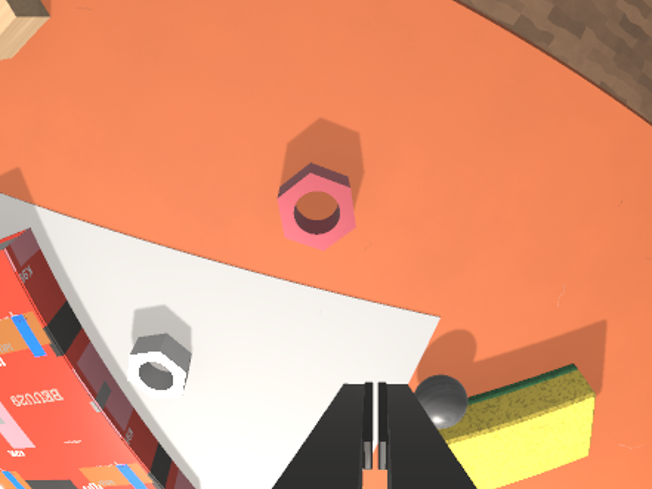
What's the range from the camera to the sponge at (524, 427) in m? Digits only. 0.252
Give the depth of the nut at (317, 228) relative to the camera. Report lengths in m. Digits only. 0.22
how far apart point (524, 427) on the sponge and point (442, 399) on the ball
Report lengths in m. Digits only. 0.058
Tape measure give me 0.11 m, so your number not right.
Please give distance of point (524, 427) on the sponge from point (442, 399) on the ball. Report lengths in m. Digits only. 0.11
